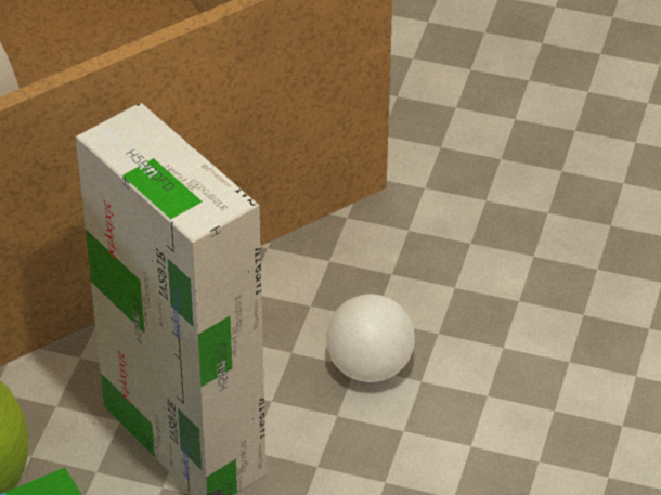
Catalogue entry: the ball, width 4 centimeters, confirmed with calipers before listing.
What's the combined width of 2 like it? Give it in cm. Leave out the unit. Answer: 8
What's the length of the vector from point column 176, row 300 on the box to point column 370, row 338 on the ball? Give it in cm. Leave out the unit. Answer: 13.5
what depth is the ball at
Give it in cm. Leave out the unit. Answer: 103
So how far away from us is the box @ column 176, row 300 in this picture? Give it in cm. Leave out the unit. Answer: 92.6
